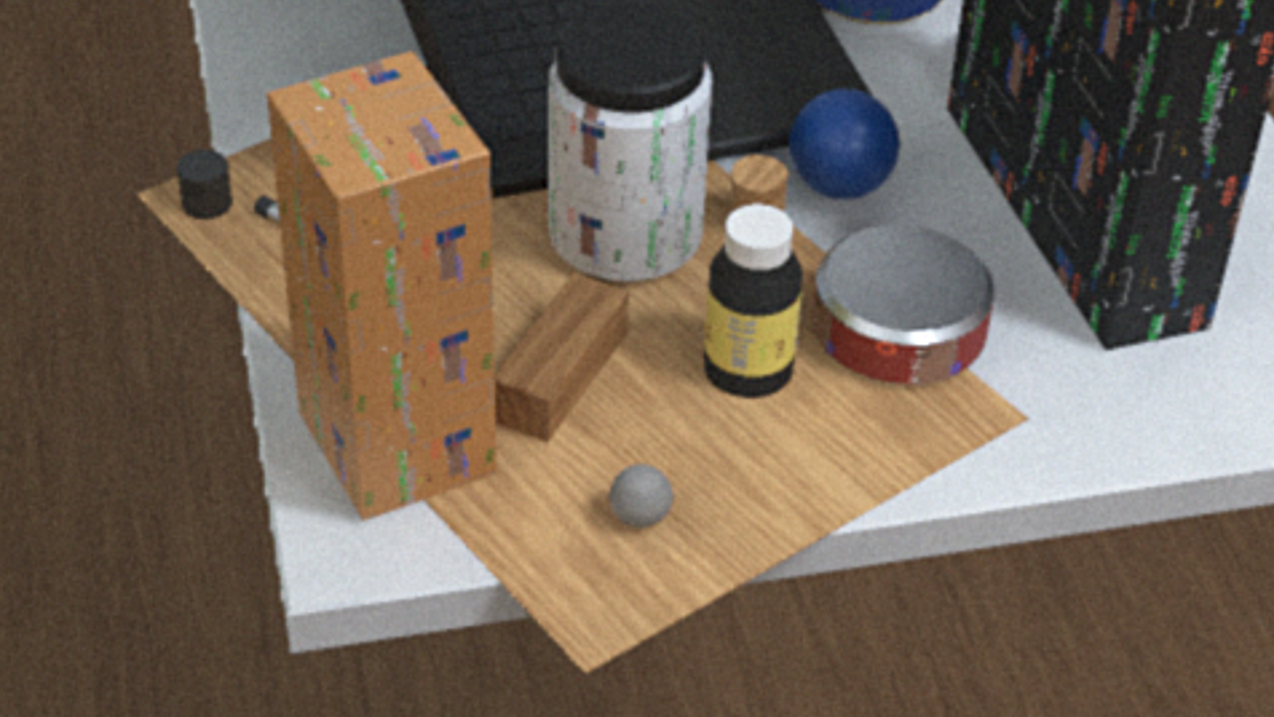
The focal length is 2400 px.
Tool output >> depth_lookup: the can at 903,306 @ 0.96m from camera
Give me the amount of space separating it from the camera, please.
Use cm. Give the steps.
Depth ≈ 96.0 cm (from the question)
There's nothing to calculate: the depth is 96.0 cm.
